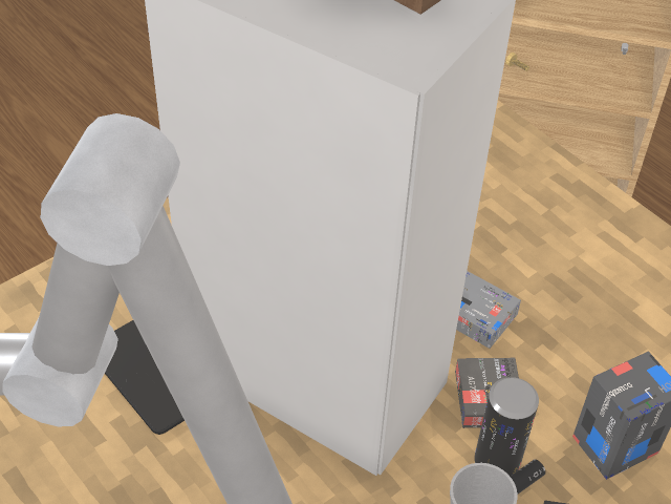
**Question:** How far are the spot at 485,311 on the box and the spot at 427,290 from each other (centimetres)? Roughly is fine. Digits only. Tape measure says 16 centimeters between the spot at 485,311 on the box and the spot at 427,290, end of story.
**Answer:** 16

